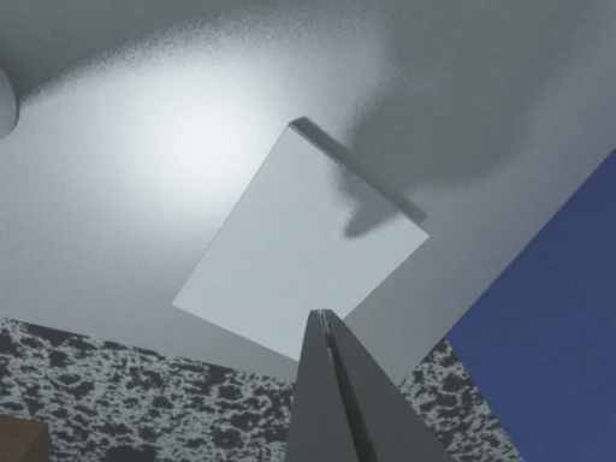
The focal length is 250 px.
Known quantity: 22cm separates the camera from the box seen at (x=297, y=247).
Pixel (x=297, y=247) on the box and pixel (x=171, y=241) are 13.4cm apart.
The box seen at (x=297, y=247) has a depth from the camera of 22cm.
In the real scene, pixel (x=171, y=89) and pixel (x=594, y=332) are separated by 65cm, point to point.
